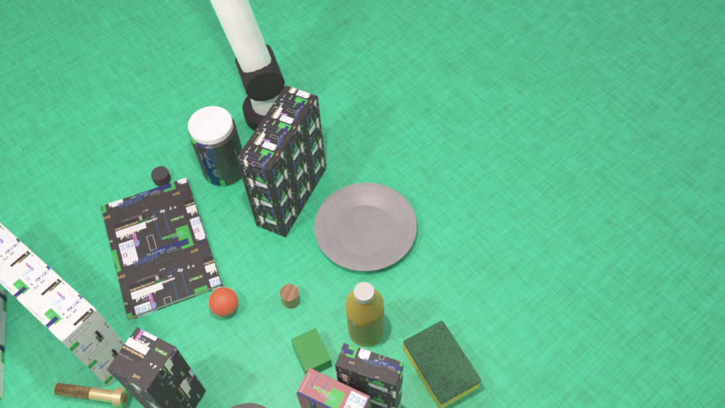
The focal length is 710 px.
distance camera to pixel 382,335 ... 116 centimeters
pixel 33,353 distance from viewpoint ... 116 centimeters
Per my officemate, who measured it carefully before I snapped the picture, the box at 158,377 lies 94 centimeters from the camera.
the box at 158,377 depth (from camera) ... 94 centimeters
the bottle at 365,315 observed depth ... 106 centimeters
